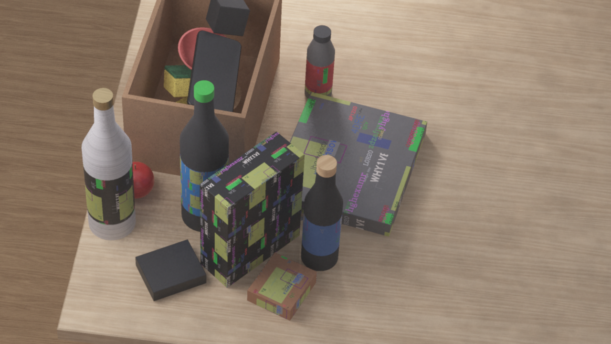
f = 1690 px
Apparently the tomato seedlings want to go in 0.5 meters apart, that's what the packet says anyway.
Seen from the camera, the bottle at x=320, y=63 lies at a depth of 2.85 meters.
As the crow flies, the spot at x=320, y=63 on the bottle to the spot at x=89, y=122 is 1.08 meters.
